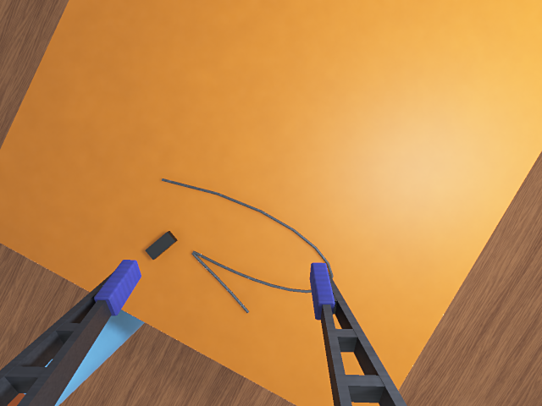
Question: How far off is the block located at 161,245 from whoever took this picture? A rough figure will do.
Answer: roughly 39 cm

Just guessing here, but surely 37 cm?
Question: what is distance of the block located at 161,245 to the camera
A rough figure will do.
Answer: roughly 39 cm

